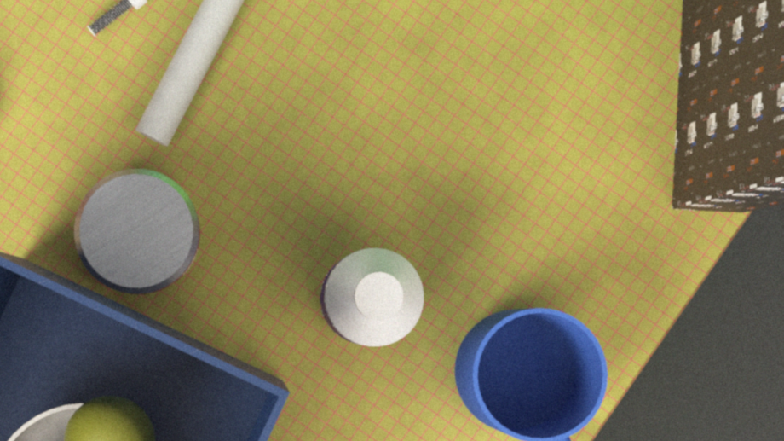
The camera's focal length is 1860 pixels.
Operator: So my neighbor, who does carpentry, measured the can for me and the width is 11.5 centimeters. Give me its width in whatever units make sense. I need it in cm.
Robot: 11.5 cm
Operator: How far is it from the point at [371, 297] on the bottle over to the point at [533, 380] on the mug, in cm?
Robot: 25.5 cm
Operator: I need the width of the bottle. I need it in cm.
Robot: 9 cm
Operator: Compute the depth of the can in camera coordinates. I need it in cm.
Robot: 170.5 cm
